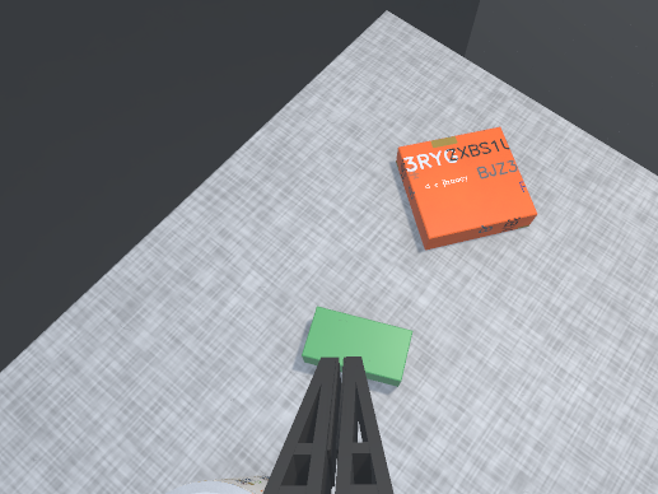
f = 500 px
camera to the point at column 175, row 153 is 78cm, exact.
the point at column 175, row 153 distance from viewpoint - 78cm
